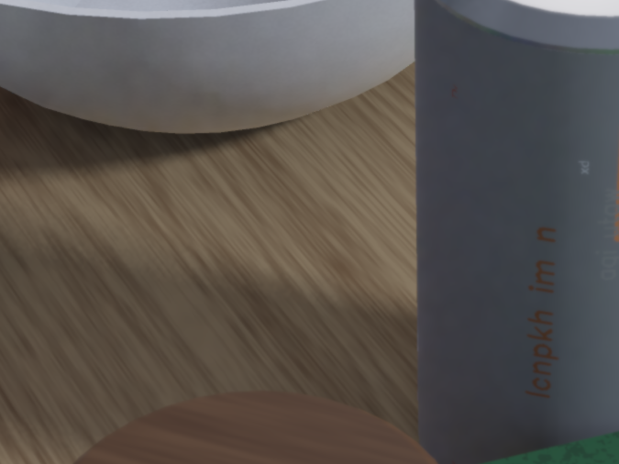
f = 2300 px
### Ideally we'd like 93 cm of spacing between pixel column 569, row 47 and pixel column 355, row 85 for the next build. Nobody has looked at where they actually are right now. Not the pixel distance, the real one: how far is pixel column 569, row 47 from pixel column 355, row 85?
roughly 16.5 cm

